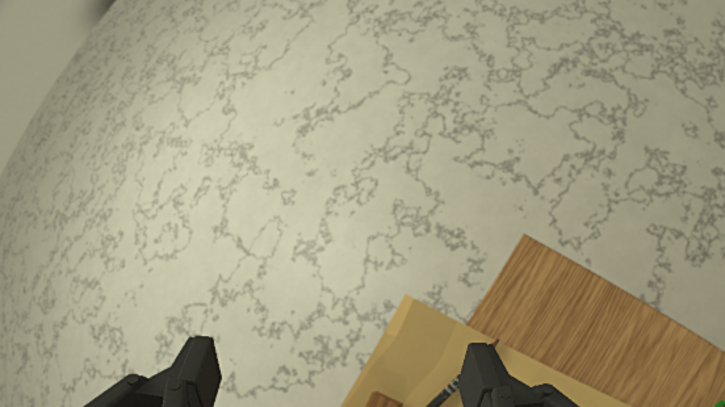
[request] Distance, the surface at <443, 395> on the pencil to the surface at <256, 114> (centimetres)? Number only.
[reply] 146.5
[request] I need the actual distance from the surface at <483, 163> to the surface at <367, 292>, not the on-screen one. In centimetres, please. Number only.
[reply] 48.2
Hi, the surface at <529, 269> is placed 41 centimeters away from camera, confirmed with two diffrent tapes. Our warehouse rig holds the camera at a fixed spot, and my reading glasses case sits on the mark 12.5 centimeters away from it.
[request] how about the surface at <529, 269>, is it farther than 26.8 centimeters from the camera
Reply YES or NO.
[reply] YES
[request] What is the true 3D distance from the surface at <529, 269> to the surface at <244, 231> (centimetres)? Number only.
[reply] 127.3
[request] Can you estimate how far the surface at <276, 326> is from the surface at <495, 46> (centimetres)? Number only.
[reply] 122.3
